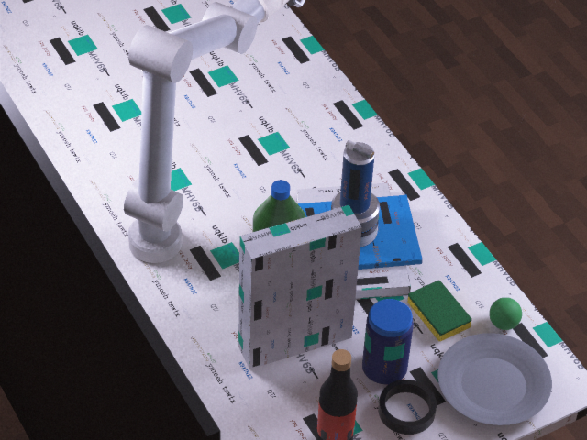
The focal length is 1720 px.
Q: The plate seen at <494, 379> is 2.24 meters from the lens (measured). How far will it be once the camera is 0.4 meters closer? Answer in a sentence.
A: Going by the figure you gave, it's 1.84 meters.
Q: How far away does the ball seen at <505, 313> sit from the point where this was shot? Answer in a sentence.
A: It's 2.27 meters away.
